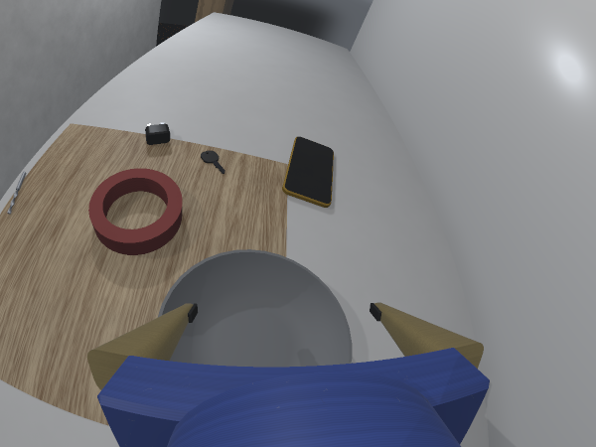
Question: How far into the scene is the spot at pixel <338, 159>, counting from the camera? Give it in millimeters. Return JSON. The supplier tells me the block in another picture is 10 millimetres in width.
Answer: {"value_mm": 488}

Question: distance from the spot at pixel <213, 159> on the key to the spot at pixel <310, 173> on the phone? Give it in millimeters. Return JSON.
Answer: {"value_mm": 147}

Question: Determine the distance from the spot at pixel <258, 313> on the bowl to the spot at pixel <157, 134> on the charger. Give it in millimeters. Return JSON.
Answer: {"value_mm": 284}

